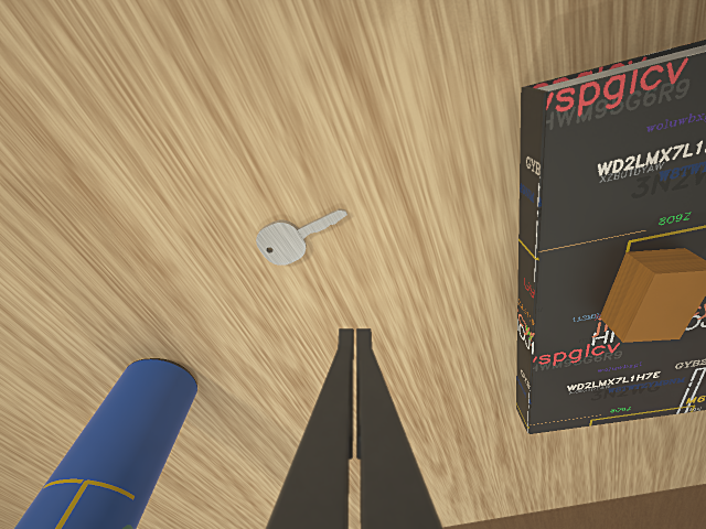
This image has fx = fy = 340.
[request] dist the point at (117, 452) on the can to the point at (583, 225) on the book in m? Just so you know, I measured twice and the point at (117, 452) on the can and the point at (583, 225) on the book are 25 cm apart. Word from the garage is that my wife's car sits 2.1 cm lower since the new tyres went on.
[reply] 0.25
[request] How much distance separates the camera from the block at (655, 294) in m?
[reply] 0.151
